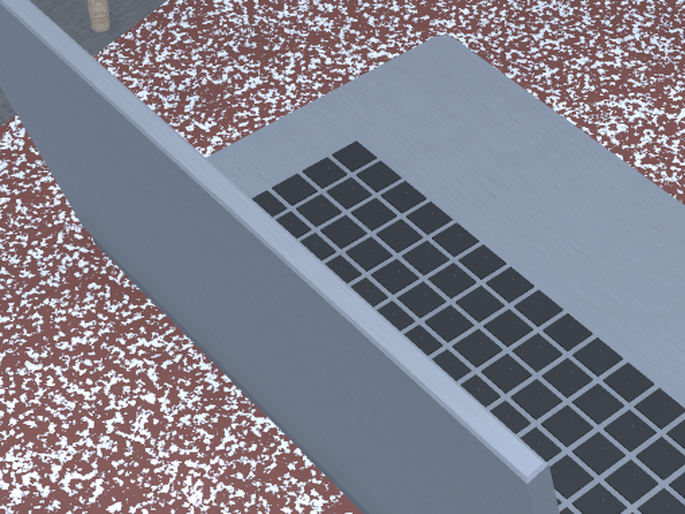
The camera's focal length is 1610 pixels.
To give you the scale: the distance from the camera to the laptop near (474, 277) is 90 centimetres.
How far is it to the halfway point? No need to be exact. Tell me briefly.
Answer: That would be 45 centimetres.
